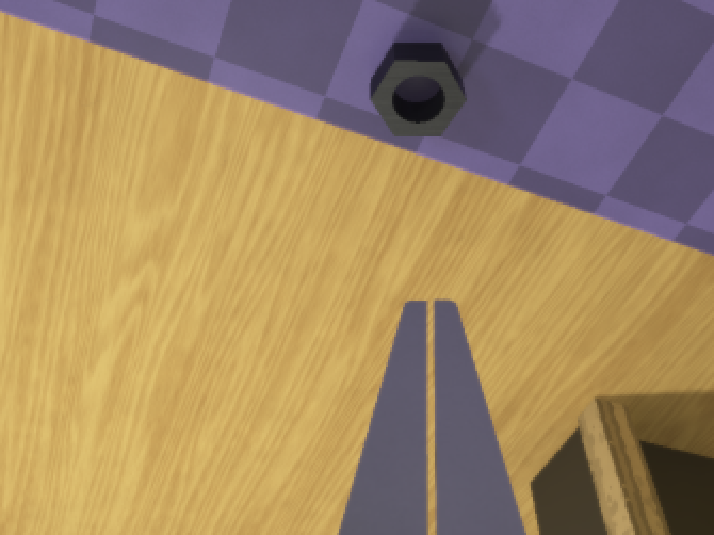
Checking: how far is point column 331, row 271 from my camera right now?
Roughly 1.218 meters from the viewpoint.
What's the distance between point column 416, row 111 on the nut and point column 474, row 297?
roughly 1.04 meters
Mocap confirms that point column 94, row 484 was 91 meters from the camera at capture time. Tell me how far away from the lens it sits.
Roughly 1.614 meters. The 91 meters figure must have the wrong number or unit.
